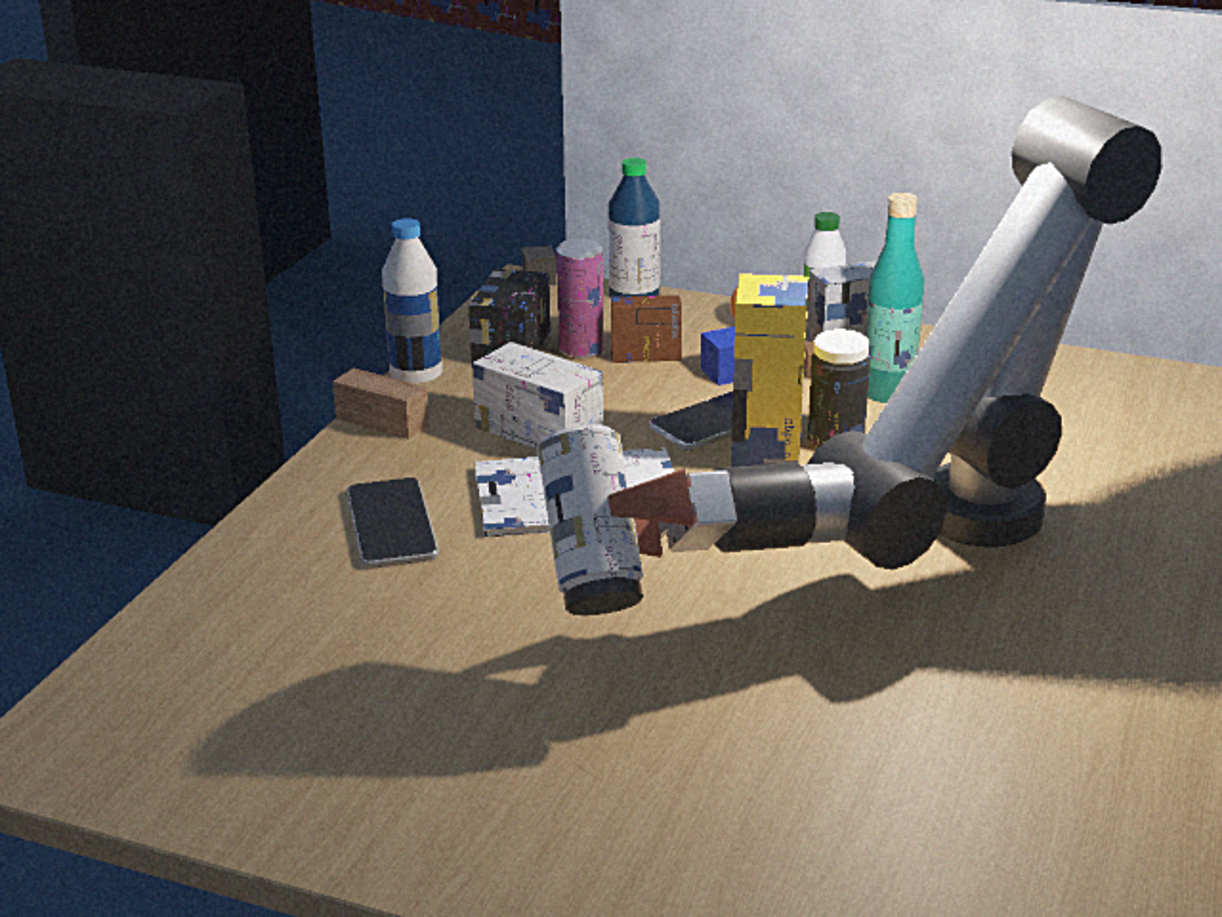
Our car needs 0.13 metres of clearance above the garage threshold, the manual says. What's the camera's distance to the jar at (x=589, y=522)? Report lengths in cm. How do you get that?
Actual span ≈ 15.8 cm
Endpoints: (576, 427), (605, 612)
Span in the image = √((605 − 576)² + (612 − 427)²) = 187 px
Focal length ≈ 1780 px
Distance = focal length × actual span ÷ span in the image = 1780 × 15.8 ÷ 187 = 150.4 cm
